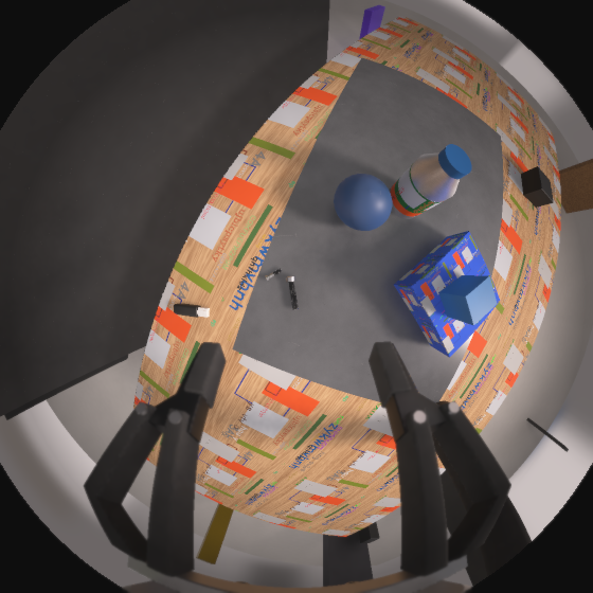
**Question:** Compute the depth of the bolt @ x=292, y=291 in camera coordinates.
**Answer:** 25 cm

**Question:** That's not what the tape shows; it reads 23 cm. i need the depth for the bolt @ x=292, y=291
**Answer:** 23 cm

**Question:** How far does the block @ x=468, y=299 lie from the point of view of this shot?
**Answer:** 14 cm

